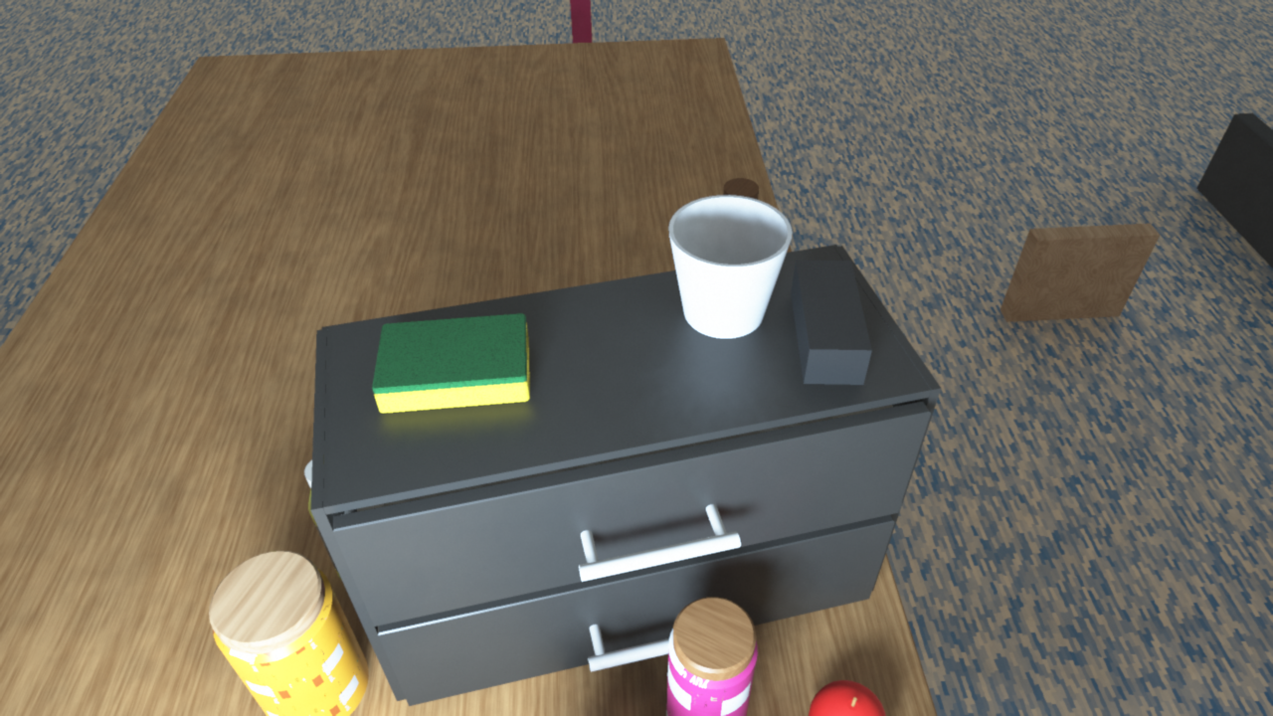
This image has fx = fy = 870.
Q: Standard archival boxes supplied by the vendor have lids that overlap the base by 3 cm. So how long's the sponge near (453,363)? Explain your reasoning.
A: Distance from the camera ≈ 60.1 cm
Endpoints: (374, 369), (528, 357)
Span in pixels = sqrt((528 - 374)^2 + (369 - 357)^2) = 154 px
Real span = distance from the camera * span in pixels / focal length = 60.1 * 154 / 870 = 10.6 cm
